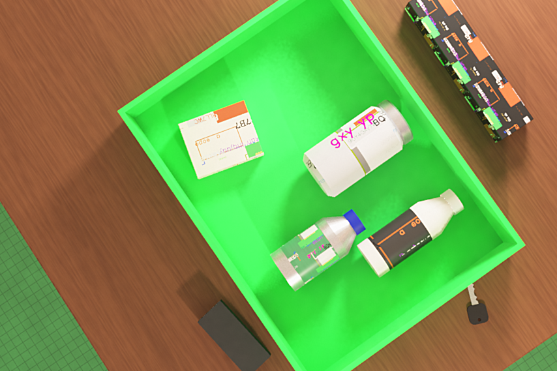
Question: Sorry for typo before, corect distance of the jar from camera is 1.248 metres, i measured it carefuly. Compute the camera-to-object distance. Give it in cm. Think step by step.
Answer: Depth ~ 124.8 cm (your figure)
So the depth is 124.8 cm.
